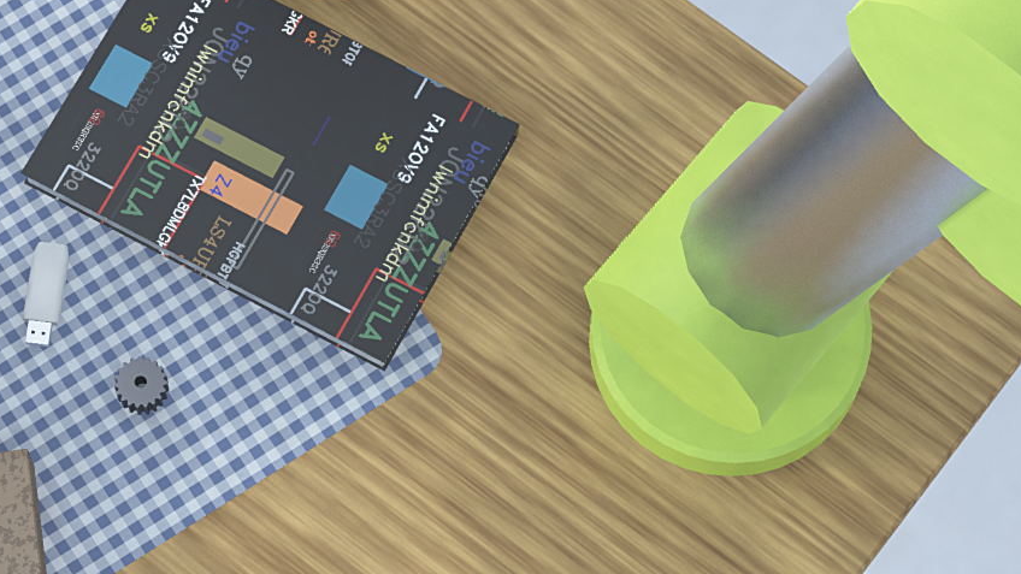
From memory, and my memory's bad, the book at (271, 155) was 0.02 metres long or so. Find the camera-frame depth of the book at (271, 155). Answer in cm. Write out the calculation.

Actual size: about 21.5 cm
Edge pixels: (91, 59), (453, 248)
Size in the image = sqrt((453 - 91)^2 + (248 - 59)^2) = 408 px
Focal length: about 3630 px
Distance = focal length * actual size / size in the image = 3630 * 21.5 / 408 = 191.3 cm
